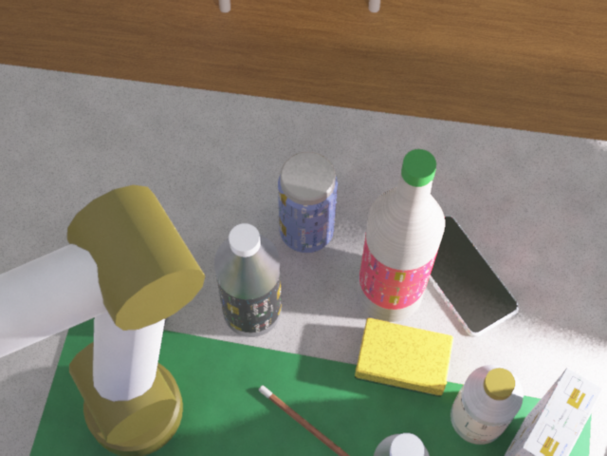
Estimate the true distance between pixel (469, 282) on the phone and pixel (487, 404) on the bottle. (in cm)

20.1 cm

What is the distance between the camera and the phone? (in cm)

113 cm

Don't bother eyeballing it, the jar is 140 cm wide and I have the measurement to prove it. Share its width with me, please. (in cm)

I think there's been a mix-up: it looks like 6.1 cm, not 140 cm.

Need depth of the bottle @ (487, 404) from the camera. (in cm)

96.4 cm

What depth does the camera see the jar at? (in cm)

103.6 cm

